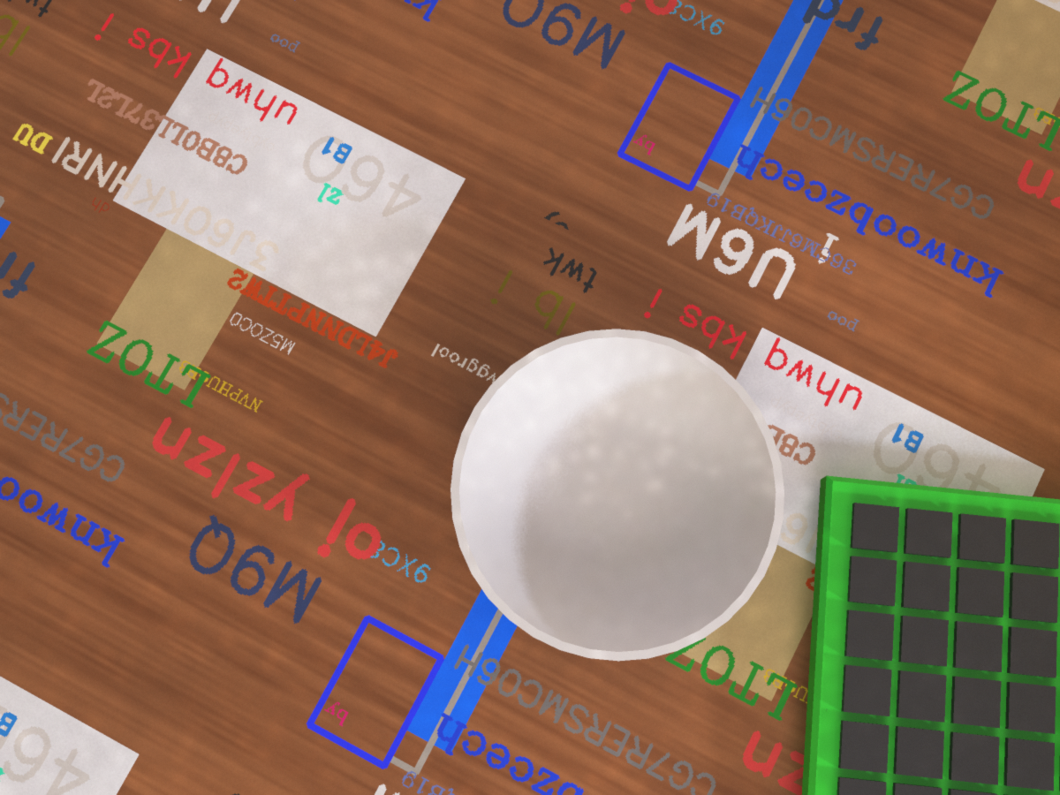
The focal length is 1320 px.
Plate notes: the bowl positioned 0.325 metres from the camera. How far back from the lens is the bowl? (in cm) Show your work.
Distance = 32.5 cm (from the question)
Answer: 32.5 cm
